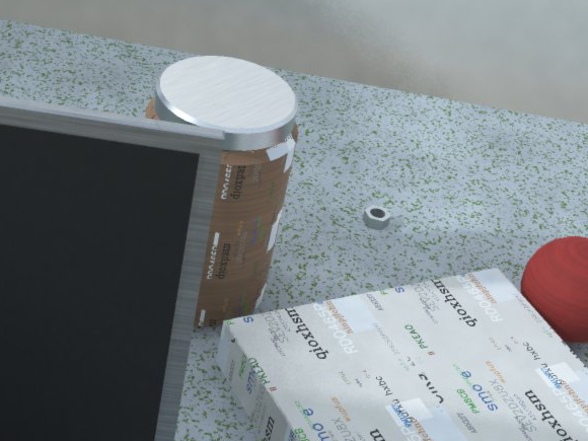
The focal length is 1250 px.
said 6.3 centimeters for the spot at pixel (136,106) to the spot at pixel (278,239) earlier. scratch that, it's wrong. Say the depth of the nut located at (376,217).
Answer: Somewhere near 85 centimeters.
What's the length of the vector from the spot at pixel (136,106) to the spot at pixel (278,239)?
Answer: It comes to 17.4 centimeters.
